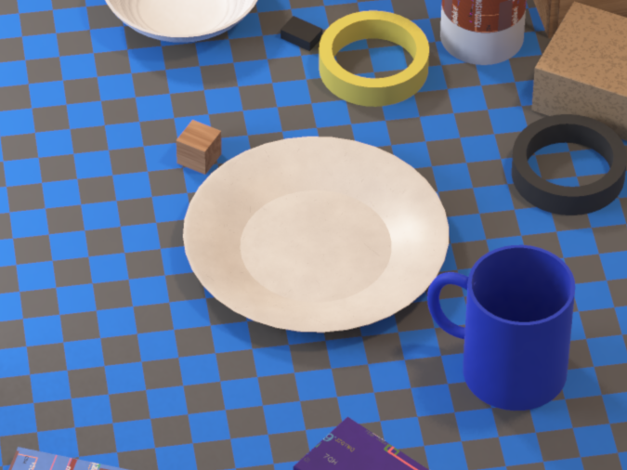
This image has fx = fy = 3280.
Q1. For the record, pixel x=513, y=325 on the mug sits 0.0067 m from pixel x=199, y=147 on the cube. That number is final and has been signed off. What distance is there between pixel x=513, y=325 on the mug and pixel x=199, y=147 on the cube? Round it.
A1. I think there's been a mix-up: it looks like 0.4 m, not 0.0067 m.

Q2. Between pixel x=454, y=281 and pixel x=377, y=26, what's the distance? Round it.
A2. Approx. 0.4 m.

